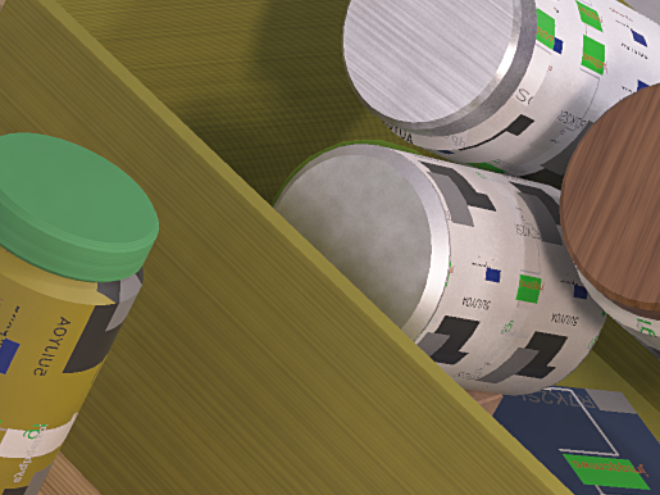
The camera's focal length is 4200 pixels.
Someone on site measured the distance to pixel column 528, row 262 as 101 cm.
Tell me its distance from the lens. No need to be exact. 101 cm.
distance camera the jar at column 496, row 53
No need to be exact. 101 cm.
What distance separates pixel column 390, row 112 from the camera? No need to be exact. 102 cm.
